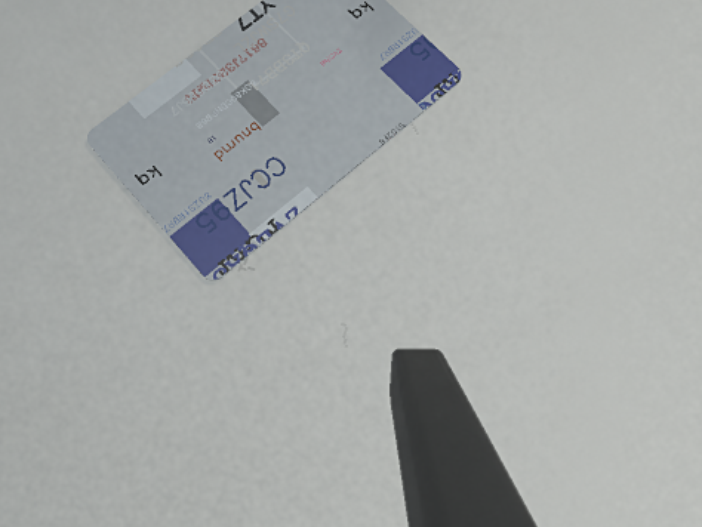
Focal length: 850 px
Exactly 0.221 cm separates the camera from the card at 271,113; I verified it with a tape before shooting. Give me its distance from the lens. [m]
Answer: 0.221 cm can't be right. It looks like about 0.221 m.
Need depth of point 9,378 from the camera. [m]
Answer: 0.2 m
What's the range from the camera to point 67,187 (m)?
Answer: 0.215 m
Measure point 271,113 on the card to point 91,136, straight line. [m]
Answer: 0.047 m
